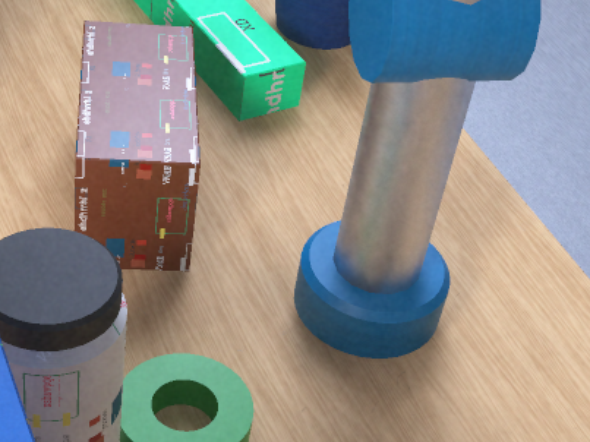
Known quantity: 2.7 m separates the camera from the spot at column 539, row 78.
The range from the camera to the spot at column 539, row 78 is 2.7 m.
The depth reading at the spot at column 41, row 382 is 0.579 m.
